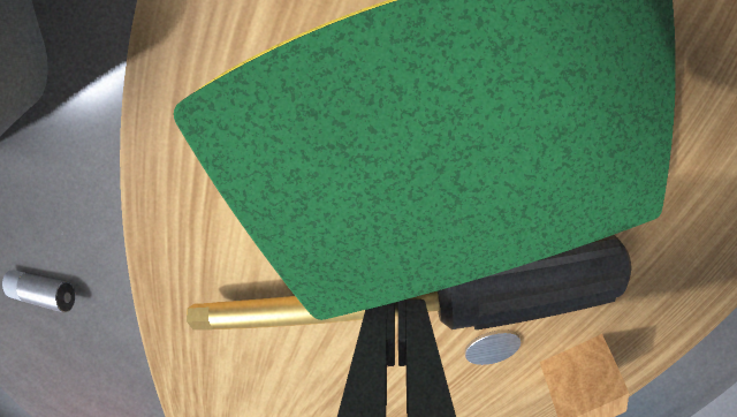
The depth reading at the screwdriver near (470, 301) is 8.8cm.
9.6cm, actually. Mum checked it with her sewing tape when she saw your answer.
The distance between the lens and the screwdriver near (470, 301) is 9.6cm.
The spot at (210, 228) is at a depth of 10.9cm.
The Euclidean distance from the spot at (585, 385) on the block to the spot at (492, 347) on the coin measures 5.7cm.
